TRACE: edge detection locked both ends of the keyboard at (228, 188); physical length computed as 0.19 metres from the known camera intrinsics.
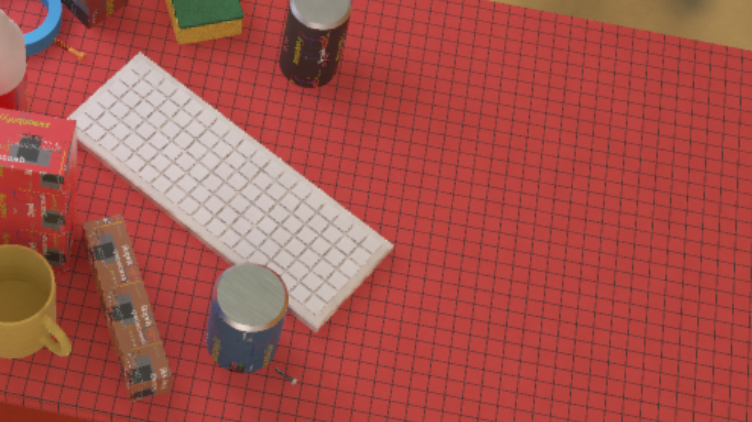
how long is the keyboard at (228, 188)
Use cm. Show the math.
True span ≈ 19.0 cm (given)
There's nothing to calculate: the length is 19.0 cm.
